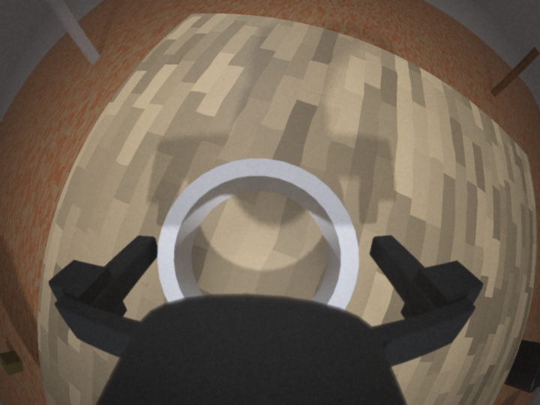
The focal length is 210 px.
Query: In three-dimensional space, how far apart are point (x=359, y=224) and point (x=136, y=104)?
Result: 0.191 metres.
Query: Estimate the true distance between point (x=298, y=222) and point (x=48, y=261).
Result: 0.211 metres.
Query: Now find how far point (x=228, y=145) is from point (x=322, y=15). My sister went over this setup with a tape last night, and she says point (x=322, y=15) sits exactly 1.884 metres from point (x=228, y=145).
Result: 1.884 metres.
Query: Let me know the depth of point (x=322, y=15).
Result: 1.207 metres.
